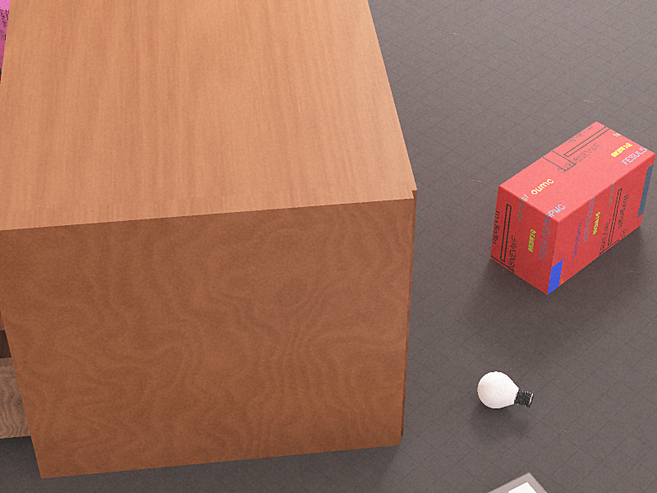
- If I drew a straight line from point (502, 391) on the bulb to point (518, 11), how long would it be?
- Between point (502, 391) on the bulb and point (518, 11), the distance is 0.566 m.
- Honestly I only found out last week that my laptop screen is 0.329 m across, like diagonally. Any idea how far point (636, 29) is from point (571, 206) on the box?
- The vector from point (571, 206) on the box to point (636, 29) has a length of 0.412 m.
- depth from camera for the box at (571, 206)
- The box at (571, 206) sits 1.028 m from the camera.
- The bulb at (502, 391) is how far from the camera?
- The depth of the bulb at (502, 391) is 0.96 m.
